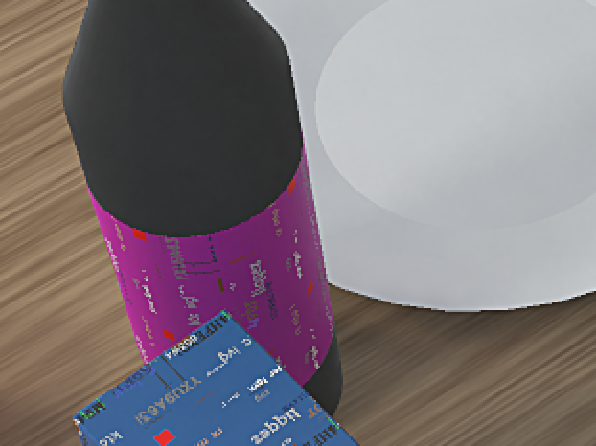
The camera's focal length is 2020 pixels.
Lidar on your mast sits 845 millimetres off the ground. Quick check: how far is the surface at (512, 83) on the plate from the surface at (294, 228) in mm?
Approximately 225 mm
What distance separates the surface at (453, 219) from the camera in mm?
Approximately 852 mm
